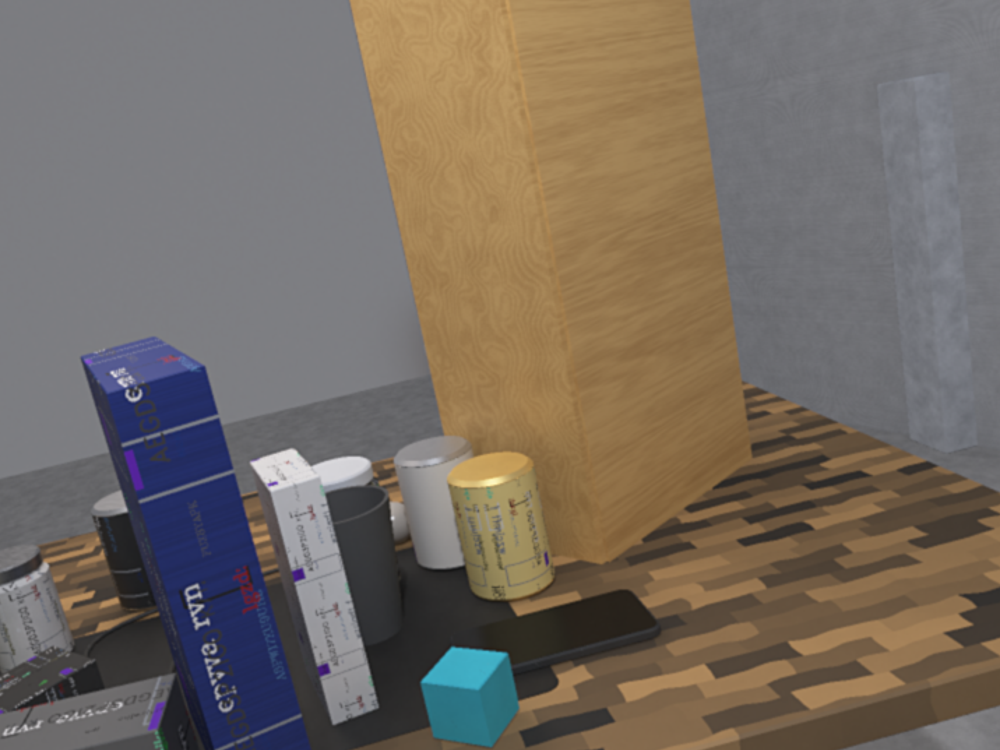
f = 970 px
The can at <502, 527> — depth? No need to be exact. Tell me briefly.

The depth of the can at <502, 527> is 79 cm.

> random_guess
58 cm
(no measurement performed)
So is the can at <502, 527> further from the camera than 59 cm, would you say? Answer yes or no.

Yes

